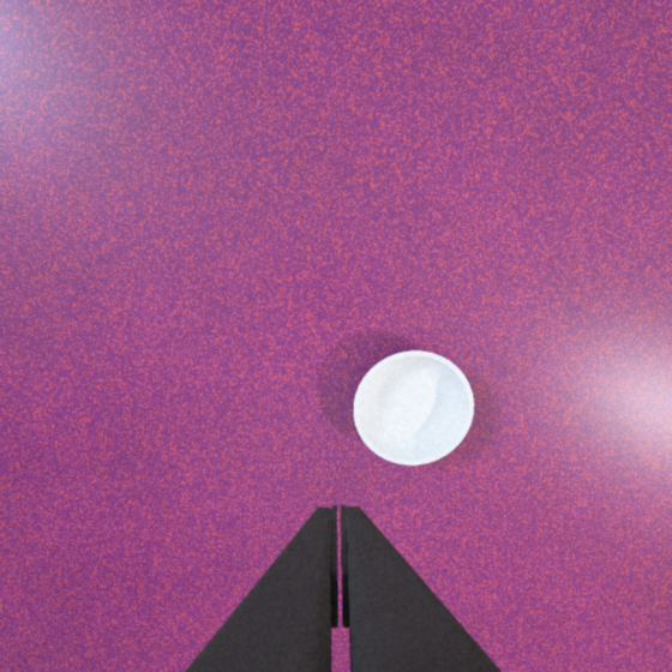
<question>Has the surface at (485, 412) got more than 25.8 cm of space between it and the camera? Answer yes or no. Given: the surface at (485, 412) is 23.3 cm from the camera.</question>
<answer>no</answer>
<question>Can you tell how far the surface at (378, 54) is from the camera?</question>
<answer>about 19.9 cm</answer>
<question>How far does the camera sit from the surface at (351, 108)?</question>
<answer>about 20.4 cm</answer>
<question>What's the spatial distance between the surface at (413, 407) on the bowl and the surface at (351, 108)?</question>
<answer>about 15.3 cm</answer>
